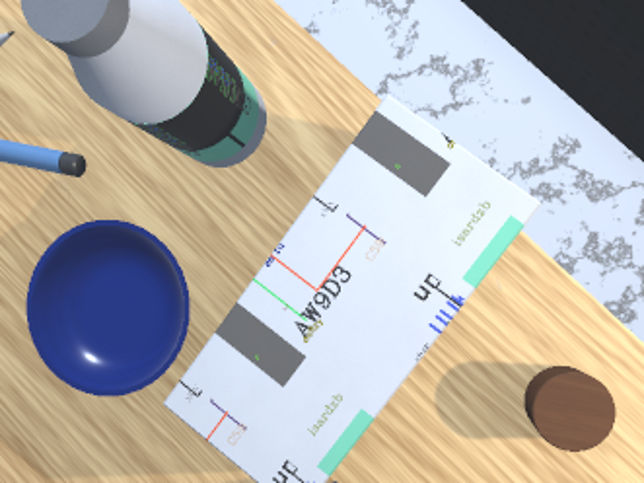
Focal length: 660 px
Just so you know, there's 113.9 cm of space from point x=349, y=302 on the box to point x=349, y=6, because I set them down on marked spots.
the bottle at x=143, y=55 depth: 24.9 cm.
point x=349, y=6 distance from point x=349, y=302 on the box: 113.9 cm.
